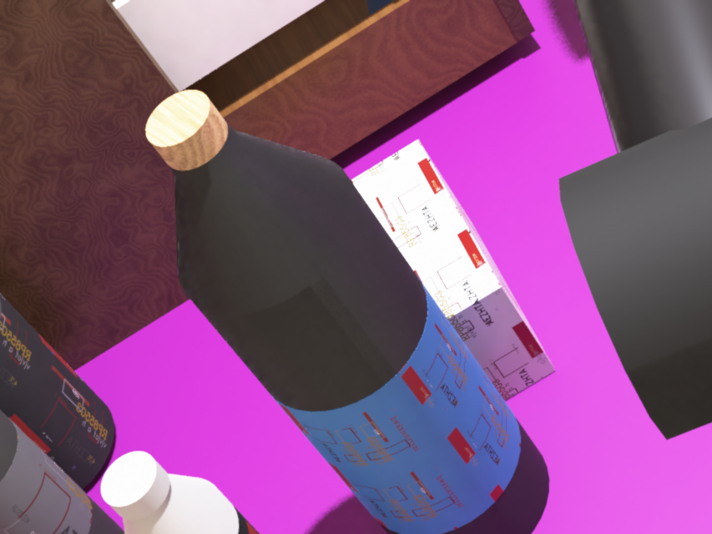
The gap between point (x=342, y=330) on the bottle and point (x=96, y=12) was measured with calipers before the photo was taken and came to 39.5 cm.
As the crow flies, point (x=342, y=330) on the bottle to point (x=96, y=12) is 39.5 cm.
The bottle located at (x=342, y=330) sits 117 cm from the camera.
